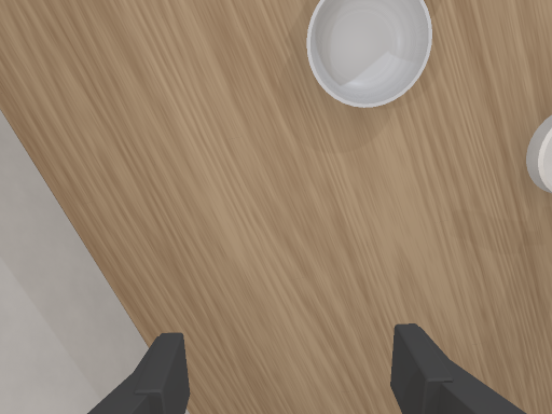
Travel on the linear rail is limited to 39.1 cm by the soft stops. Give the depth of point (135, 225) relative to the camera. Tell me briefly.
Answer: 38.4 cm or so.
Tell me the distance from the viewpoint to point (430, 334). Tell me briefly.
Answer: The camera is 43.3 cm from point (430, 334).
